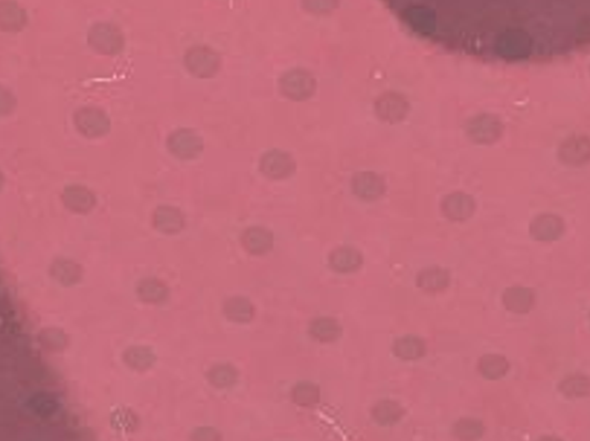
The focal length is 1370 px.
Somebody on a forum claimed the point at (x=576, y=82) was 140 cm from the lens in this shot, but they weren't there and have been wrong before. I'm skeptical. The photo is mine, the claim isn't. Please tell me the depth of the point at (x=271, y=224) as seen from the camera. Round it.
The camera is 40 cm from the point at (x=271, y=224).

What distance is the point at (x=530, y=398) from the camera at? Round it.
About 42 cm.

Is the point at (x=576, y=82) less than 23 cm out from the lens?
no

